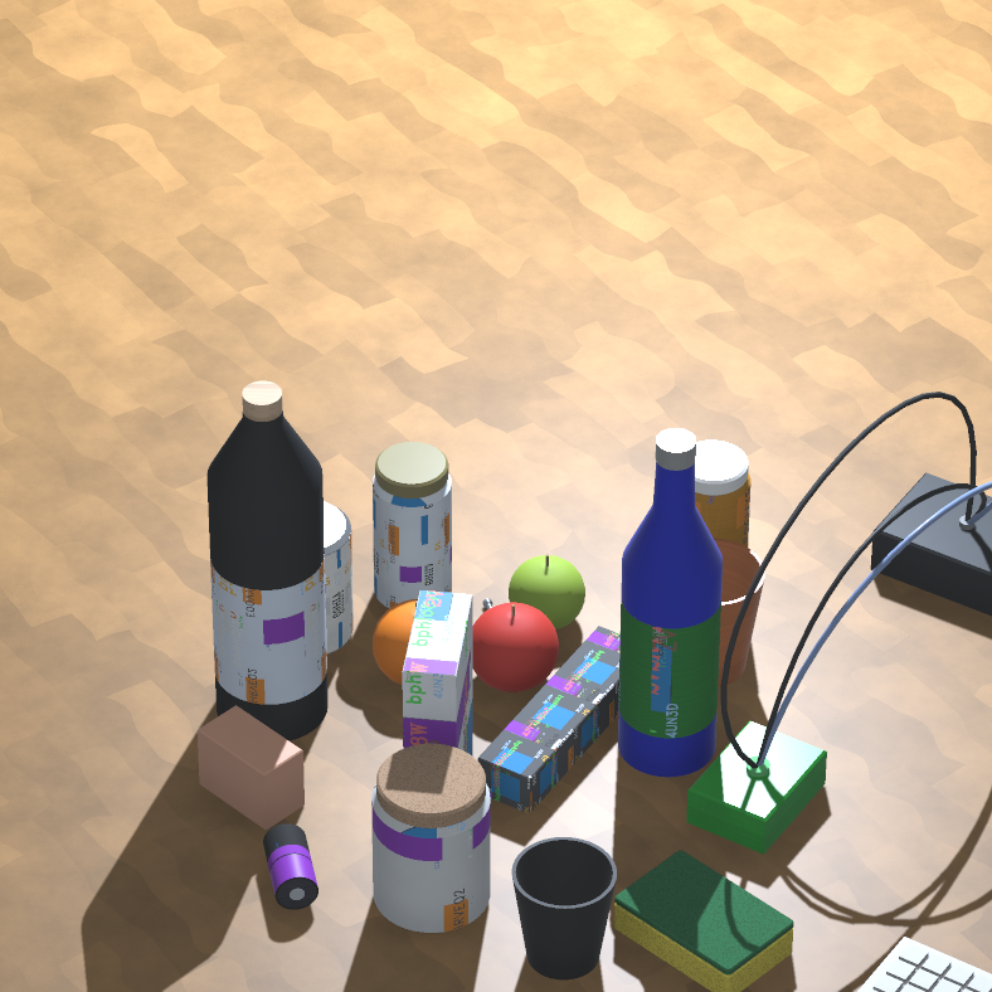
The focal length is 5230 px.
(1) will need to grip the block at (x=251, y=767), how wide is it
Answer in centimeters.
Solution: 7 centimeters
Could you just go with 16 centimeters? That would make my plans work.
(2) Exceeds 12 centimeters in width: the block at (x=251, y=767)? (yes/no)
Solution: no
